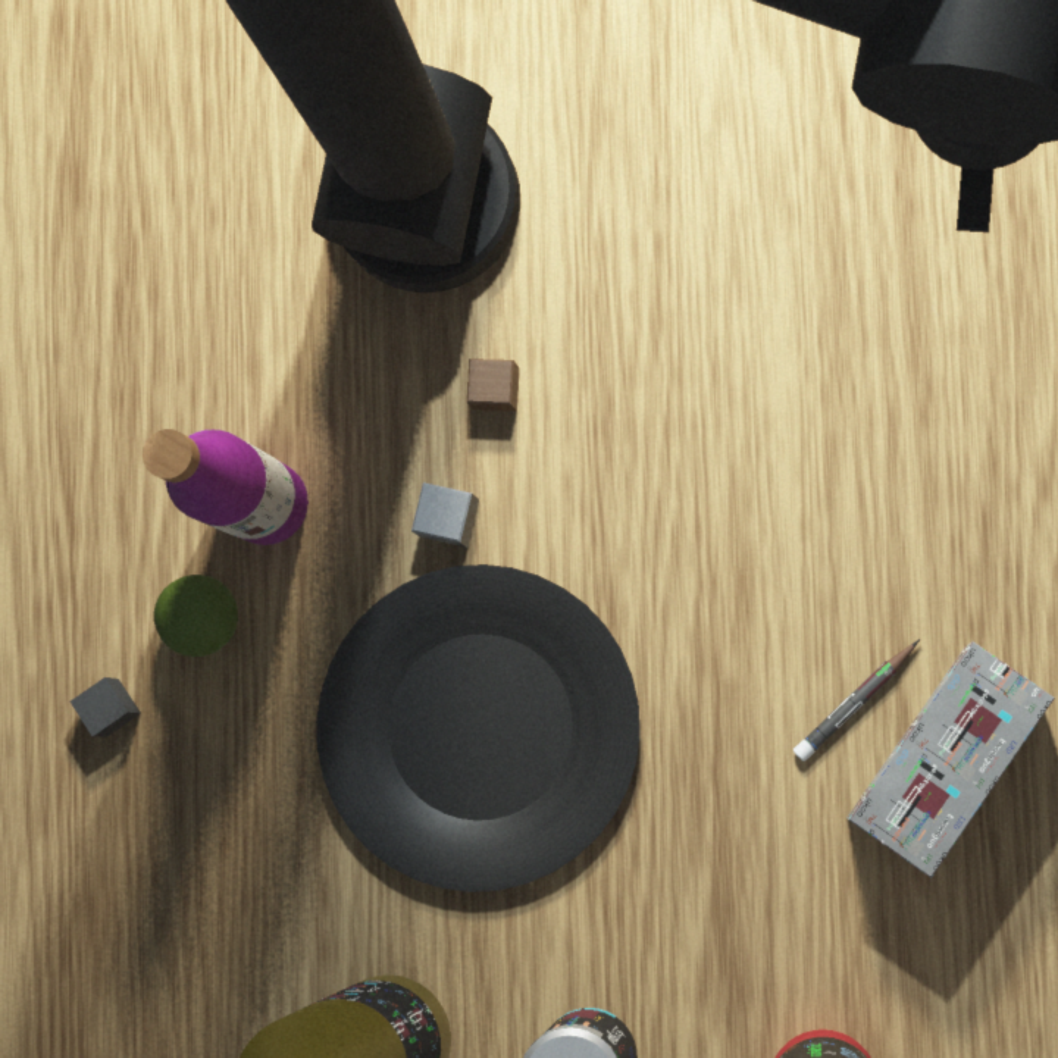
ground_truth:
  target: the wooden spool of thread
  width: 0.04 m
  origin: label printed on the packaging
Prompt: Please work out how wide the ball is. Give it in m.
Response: Just about 0.05 m.

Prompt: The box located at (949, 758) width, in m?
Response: I'd estimate 0.07 m.

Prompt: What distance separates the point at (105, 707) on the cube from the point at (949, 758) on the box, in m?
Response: Just about 0.58 m.

